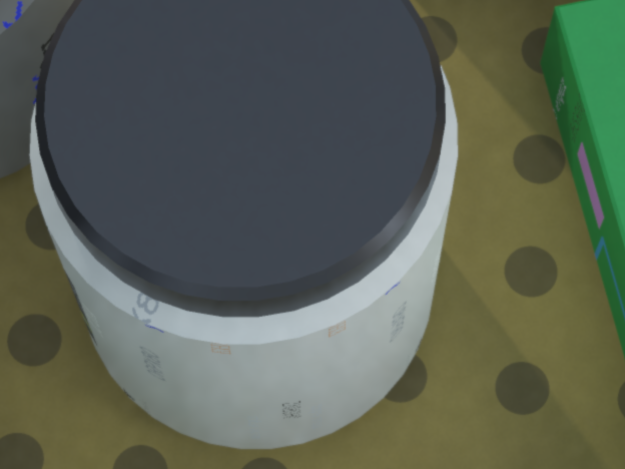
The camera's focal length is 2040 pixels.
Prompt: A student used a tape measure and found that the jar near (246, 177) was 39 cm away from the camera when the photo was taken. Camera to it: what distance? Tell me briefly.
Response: 39 cm, as you mentioned.

